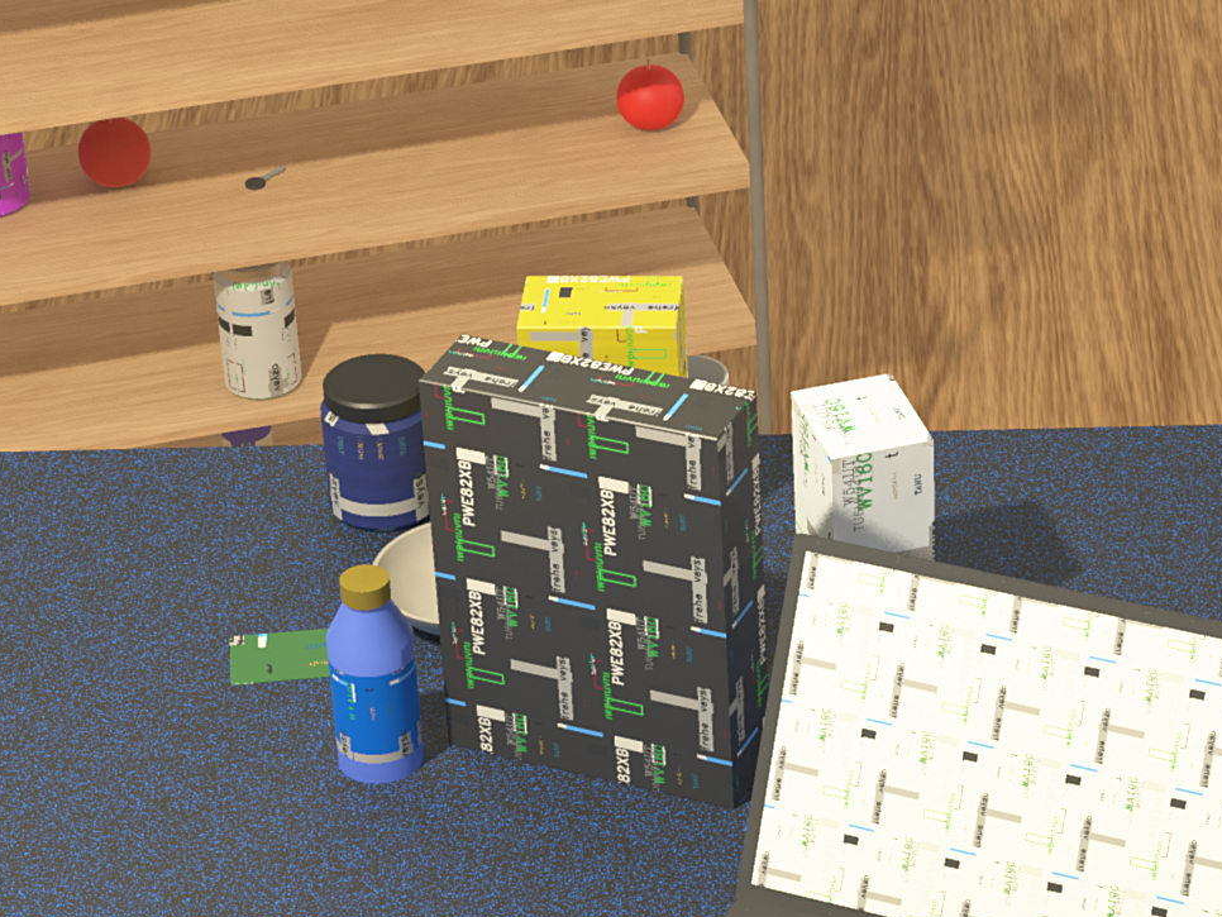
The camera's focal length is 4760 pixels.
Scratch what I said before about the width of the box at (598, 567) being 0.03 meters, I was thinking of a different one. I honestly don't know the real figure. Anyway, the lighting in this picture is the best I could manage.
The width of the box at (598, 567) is 0.2 meters.
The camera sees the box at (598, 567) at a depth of 2.81 meters.
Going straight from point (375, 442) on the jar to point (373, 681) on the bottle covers 0.28 meters.
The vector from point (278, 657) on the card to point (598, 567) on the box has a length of 0.3 meters.
